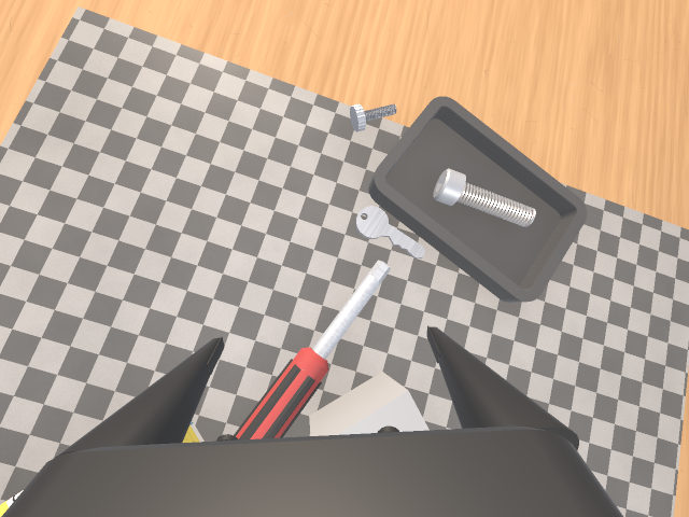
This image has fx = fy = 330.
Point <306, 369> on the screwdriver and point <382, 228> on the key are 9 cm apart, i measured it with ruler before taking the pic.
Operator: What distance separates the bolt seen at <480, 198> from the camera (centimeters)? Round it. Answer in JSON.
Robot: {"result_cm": 19}
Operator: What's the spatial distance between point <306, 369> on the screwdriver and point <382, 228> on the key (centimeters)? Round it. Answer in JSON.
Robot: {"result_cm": 9}
